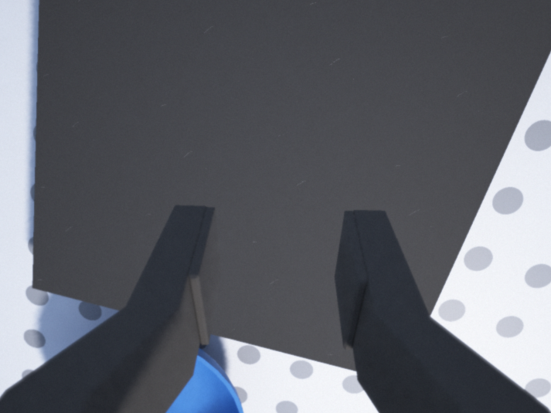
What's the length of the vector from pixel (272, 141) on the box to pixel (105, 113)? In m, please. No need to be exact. 0.09
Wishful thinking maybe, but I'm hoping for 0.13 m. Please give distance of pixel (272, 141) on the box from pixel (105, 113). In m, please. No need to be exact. 0.09
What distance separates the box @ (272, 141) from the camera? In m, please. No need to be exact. 0.21
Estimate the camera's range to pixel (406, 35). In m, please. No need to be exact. 0.18
